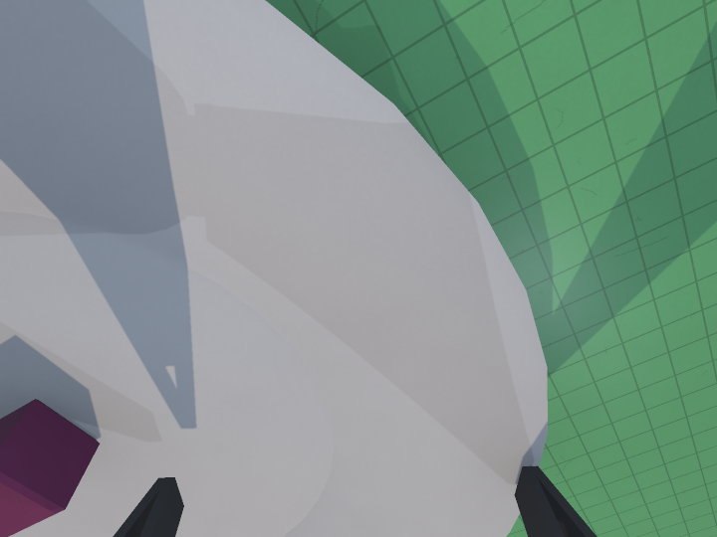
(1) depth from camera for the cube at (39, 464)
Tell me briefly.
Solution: 10.9 centimetres.
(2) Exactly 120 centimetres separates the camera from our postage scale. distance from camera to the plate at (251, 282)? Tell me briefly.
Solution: Approximately 9.9 centimetres.
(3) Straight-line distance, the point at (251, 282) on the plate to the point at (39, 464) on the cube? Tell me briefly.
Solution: That's roughly 7 centimetres.
